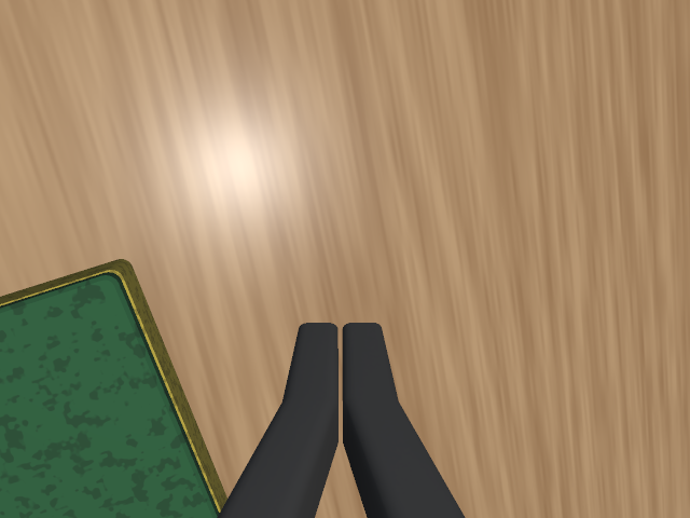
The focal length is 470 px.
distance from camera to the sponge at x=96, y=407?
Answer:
The scene depth at the sponge at x=96, y=407 is 12.3 cm.
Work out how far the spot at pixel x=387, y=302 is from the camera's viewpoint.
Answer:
Along the camera's viewing axis, the spot at pixel x=387, y=302 is 17.1 cm out.
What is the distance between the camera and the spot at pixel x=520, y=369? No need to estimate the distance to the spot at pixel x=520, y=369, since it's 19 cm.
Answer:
Seen from the camera, the spot at pixel x=520, y=369 lies at a depth of 19 cm.
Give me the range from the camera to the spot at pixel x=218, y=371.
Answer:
Relative to the camera, the spot at pixel x=218, y=371 sits at a depth of 15.6 cm.
